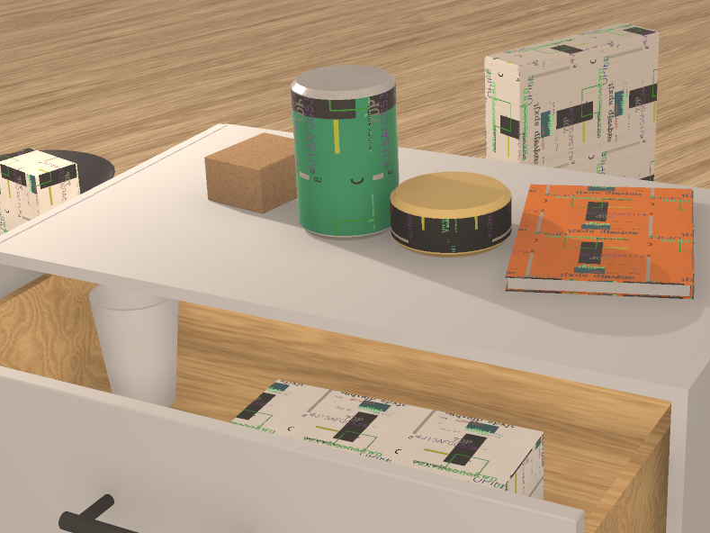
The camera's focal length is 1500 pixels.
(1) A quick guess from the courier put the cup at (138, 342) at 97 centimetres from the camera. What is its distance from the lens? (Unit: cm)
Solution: 111.5 centimetres
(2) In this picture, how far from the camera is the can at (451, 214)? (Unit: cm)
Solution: 101.4 centimetres
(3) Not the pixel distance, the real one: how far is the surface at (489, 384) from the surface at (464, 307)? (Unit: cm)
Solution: 18.9 centimetres
